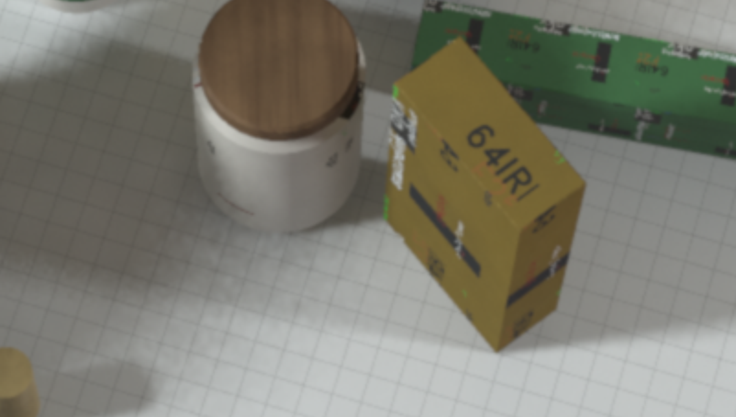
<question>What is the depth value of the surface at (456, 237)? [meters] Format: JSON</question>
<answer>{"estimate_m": 1.58}</answer>
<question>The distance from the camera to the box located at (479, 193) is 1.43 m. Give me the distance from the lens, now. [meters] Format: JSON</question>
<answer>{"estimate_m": 1.43}</answer>
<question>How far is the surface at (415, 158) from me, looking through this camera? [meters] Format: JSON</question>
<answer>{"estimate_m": 1.48}</answer>
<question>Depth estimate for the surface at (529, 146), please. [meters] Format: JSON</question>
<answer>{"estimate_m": 1.43}</answer>
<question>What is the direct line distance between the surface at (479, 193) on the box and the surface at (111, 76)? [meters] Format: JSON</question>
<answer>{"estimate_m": 0.27}</answer>
